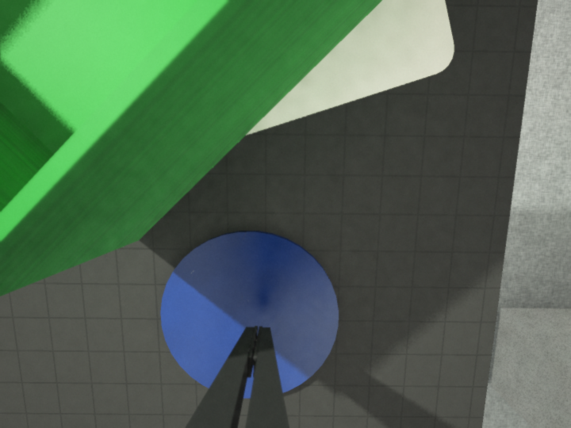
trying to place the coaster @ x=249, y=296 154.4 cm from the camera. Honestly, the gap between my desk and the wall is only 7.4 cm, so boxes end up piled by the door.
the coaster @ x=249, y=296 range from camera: 13.9 cm
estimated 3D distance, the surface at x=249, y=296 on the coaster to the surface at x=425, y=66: 15.3 cm
